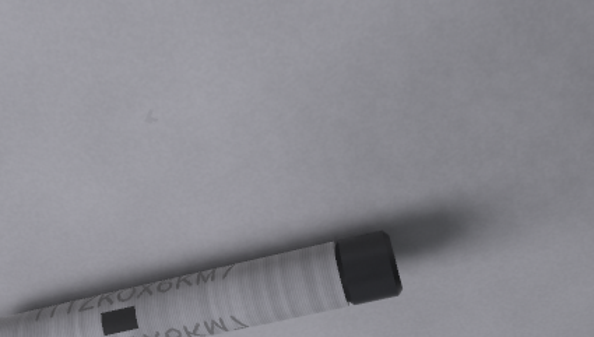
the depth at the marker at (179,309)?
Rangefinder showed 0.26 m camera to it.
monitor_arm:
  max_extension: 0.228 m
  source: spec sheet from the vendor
0.26 m
